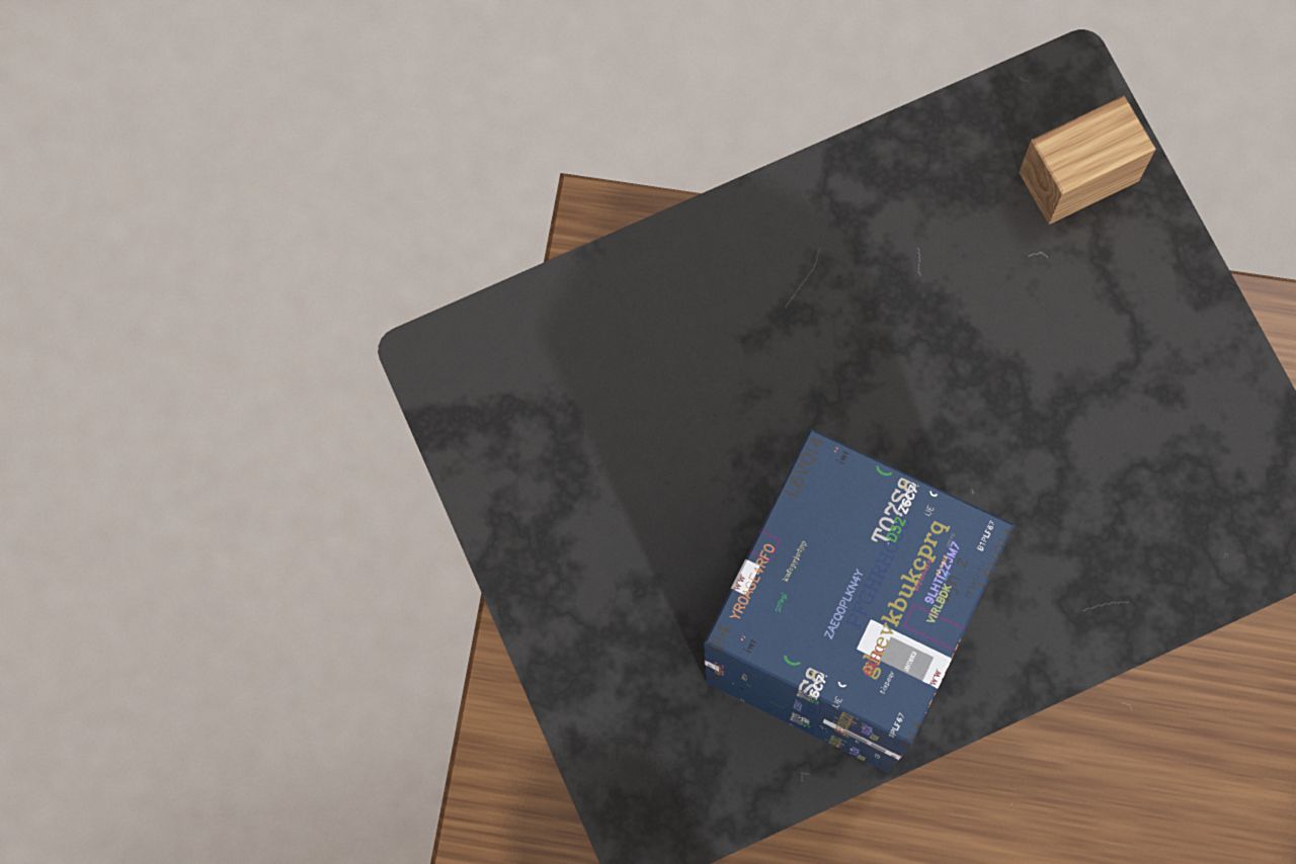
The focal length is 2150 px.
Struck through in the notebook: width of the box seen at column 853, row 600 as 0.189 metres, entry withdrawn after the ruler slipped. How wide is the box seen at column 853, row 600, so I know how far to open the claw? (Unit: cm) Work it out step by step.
Distance from the camera ~ 67.5 cm
Opposite edges: (751, 550), (954, 650)
Span in the image = sqrt((954 - 751)**2 + (650 - 550)**2) = 226 px
Actual span = distance from the camera * span in the image / focal length = 67.5 * 226 / 2150 = 7.1 cm
